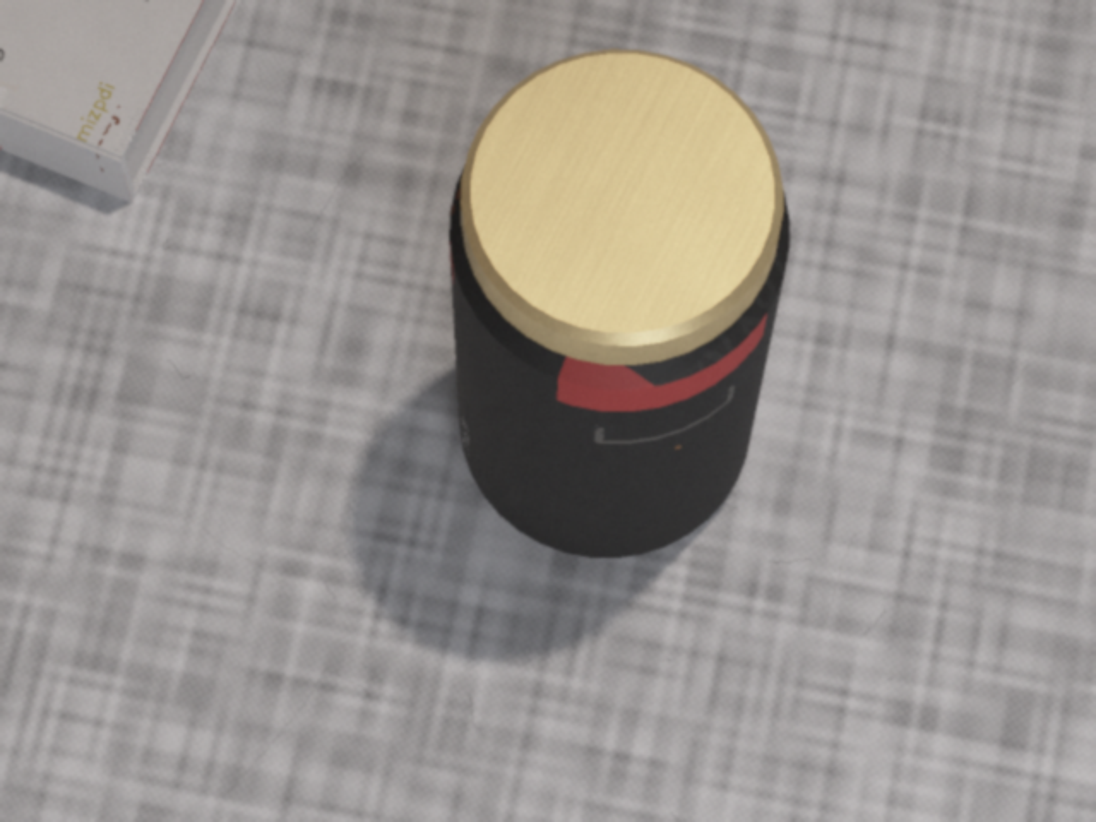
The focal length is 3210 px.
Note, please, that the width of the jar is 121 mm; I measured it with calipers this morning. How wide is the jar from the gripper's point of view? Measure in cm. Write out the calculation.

Real size ≈ 12.1 cm (from the question)
There's nothing to calculate: the width is 12.1 cm.
